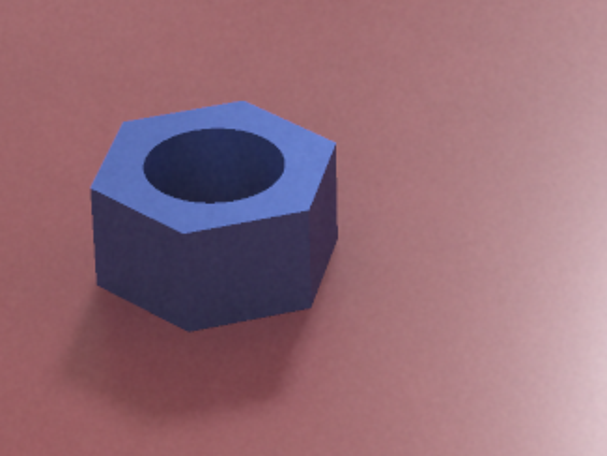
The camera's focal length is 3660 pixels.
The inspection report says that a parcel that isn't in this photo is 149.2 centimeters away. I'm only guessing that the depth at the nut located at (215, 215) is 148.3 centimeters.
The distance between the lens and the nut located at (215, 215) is 62.3 centimeters.
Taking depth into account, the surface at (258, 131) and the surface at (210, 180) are 1.4 centimeters apart.
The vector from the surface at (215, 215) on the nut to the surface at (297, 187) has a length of 1.6 centimeters.
